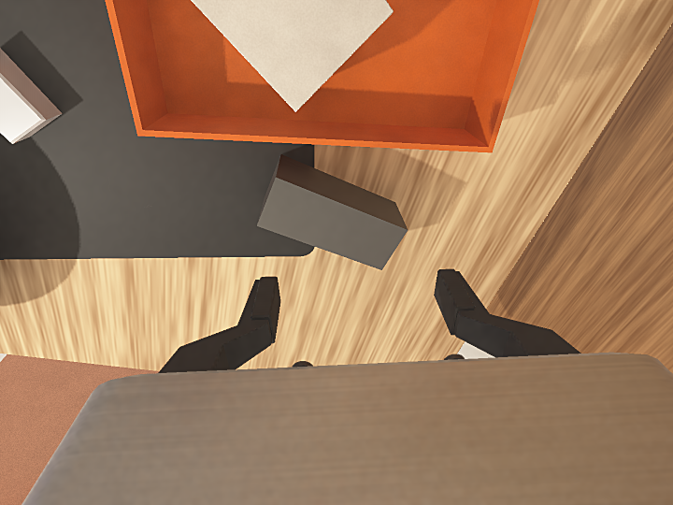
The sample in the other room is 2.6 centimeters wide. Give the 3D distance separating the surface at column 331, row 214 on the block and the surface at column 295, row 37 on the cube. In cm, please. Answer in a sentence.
The 3D distance between the surface at column 331, row 214 on the block and the surface at column 295, row 37 on the cube comes to 9.4 centimeters.

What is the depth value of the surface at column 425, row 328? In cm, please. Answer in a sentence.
The camera is separated from the surface at column 425, row 328 by 32.8 centimeters.

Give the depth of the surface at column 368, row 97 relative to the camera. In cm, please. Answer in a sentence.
The distance between the lens and the surface at column 368, row 97 is 21.1 centimeters.

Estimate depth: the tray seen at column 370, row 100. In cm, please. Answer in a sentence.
The range from the camera to the tray seen at column 370, row 100 is 21.2 centimeters.

